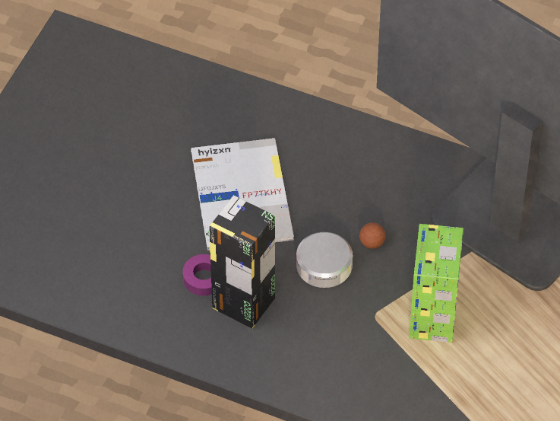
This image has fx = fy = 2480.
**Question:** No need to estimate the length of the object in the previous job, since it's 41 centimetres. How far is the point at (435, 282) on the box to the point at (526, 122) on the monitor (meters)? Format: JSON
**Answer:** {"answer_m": 0.27}

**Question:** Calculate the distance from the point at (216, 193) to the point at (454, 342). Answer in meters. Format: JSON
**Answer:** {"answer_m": 0.45}

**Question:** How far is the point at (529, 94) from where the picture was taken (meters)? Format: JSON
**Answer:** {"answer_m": 3.56}

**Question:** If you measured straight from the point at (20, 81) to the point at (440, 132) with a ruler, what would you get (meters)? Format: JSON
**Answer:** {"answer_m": 1.23}

